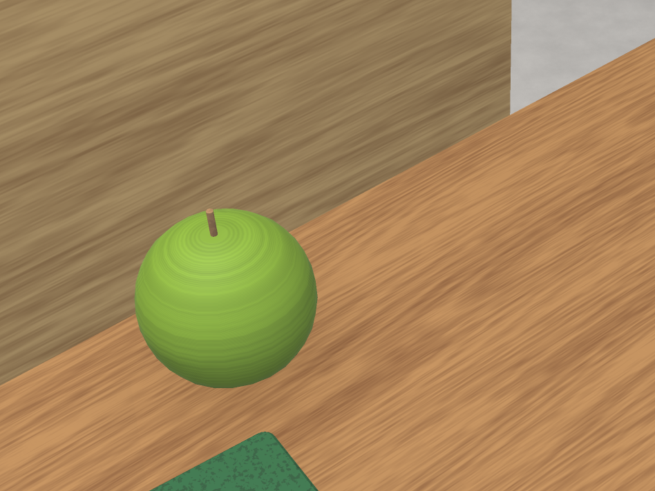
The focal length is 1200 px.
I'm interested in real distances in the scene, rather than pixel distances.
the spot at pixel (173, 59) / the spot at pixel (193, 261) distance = 41 centimetres
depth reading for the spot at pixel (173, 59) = 79 centimetres
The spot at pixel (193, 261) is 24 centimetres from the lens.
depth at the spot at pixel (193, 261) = 24 centimetres
